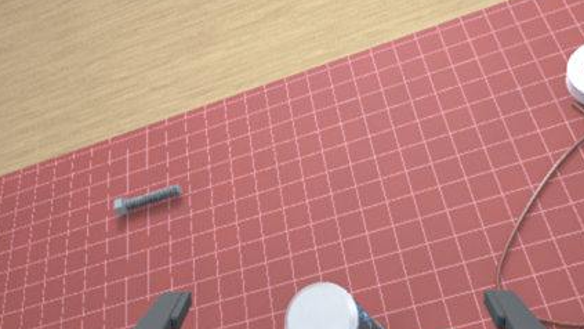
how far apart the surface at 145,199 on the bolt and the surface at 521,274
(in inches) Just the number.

16

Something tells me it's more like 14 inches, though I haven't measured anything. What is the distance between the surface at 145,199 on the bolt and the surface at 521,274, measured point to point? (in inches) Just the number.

16

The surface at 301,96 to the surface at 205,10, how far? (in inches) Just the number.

54

